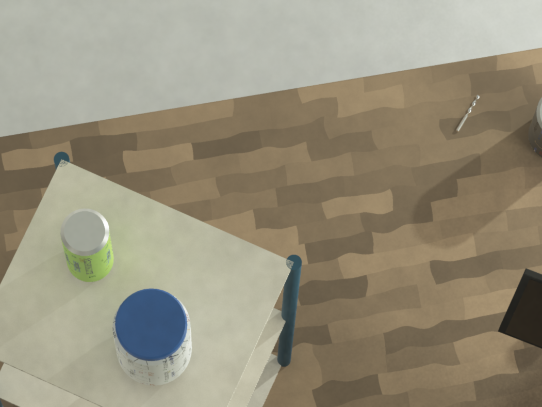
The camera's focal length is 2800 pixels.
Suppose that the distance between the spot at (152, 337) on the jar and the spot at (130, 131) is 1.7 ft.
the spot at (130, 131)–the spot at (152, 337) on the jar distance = 1.7 ft
